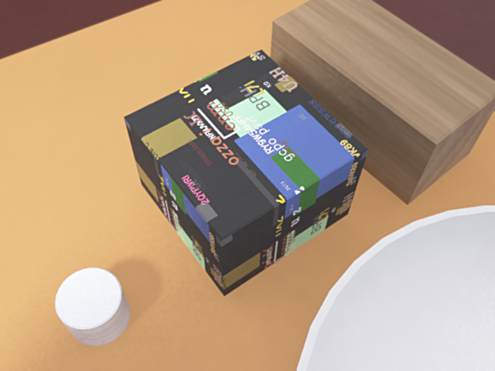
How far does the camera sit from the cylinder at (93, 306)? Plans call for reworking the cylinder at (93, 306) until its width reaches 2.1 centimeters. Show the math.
Actual size ≈ 2.6 cm
Edge pixels: (64, 324), (121, 290)
Apparent size = √((121 - 64)² + (324 - 290)²) = 66 px
Focal length ≈ 540 px
Distance = focal length × actual size / apparent size = 540 × 2.6 / 66 = 21.3 cm
